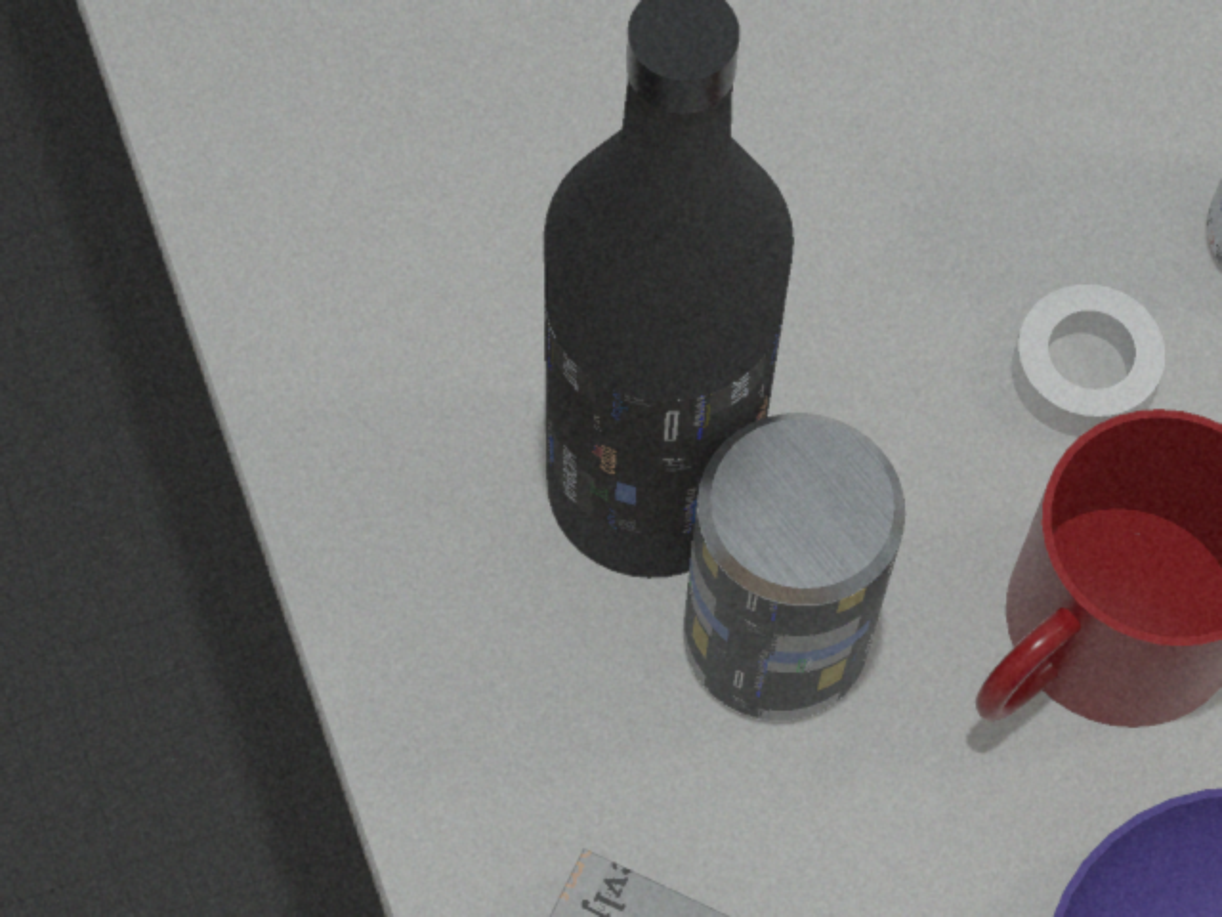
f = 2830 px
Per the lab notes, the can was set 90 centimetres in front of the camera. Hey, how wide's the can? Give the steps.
Distance from the camera = 90.0 cm (from the question)
Opposite edges: (694, 539), (885, 594)
Size in pixels = √((885 - 694)² + (594 - 539)²) = 199 px
Physical size = distance from the camera × size in pixels / focal length = 90.0 × 199 / 2830 = 6.3 cm
